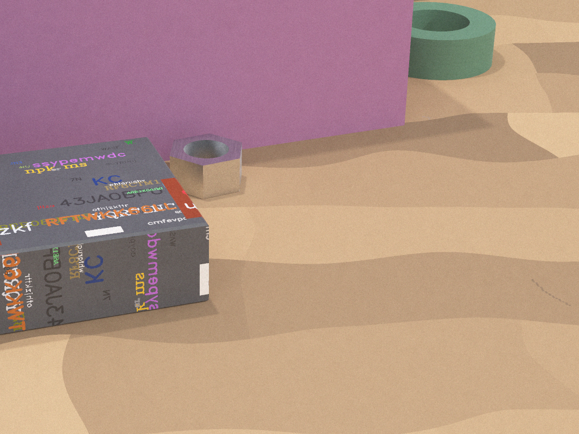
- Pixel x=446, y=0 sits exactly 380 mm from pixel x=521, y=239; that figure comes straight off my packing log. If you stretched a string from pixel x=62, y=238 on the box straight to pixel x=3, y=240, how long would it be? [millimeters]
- 24 mm
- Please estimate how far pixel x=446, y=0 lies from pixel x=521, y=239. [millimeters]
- 380 mm
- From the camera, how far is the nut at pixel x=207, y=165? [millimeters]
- 652 mm
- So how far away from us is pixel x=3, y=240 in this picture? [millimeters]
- 533 mm
